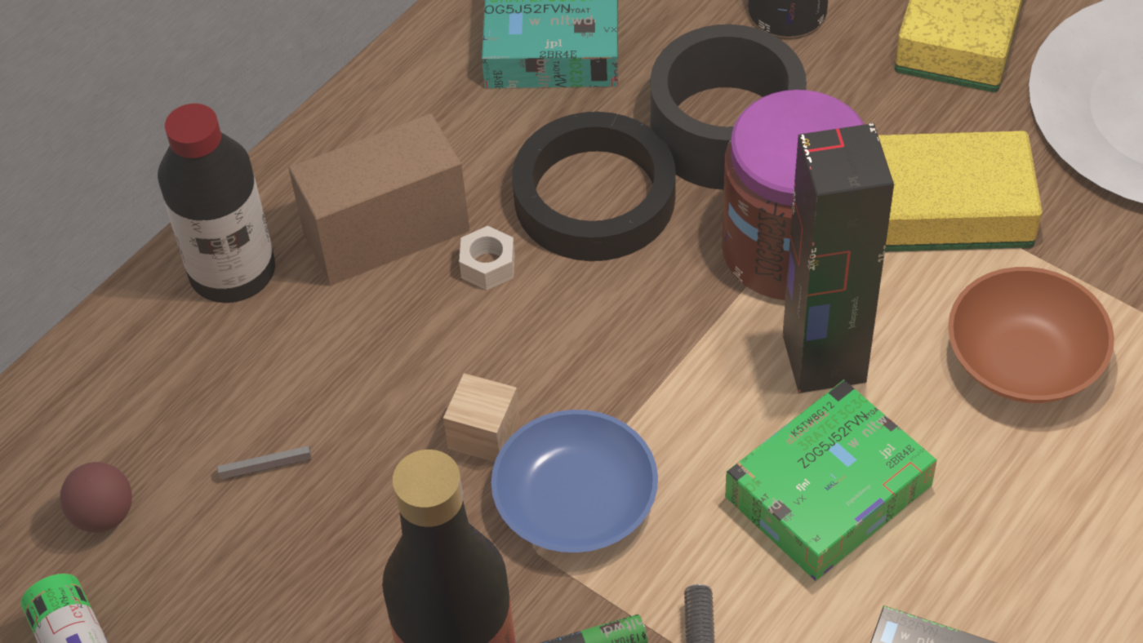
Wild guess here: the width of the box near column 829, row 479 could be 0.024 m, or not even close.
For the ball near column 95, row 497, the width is 0.039 m.
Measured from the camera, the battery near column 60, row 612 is 1.111 m away.
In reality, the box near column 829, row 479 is 0.097 m wide.
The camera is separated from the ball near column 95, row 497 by 1.148 m.
